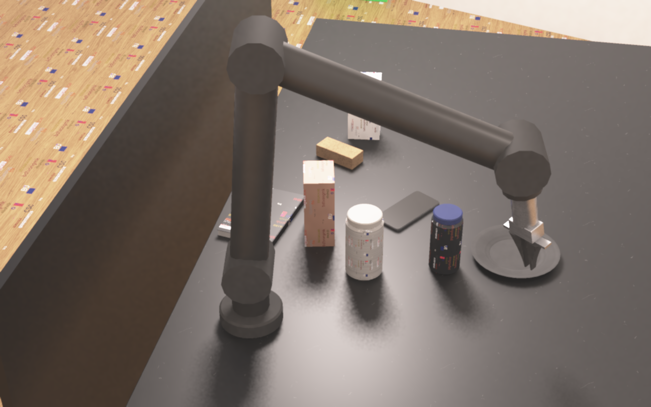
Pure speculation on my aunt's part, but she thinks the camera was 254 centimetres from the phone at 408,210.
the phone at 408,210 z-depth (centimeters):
244
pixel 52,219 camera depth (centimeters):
190
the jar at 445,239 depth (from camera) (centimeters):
221
